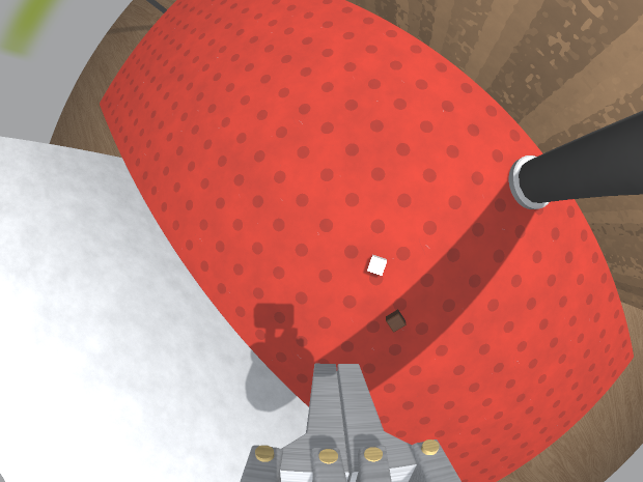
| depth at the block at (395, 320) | 0.371 meters |
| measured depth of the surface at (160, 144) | 0.497 meters |
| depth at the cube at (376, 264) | 0.374 meters |
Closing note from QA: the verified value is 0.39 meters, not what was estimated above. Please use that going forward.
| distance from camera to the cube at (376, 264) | 0.39 meters |
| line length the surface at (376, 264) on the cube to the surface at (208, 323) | 0.598 meters |
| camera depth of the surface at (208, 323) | 0.724 meters |
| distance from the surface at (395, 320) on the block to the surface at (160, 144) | 0.653 meters |
